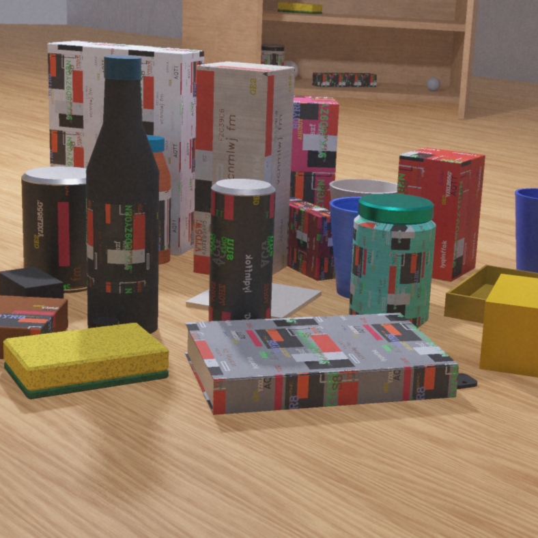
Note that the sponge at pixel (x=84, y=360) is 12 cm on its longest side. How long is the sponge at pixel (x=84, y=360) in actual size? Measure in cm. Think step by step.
Real span ≈ 12.0 cm, as given
No estimate is needed, so the answer is 12.0 cm.
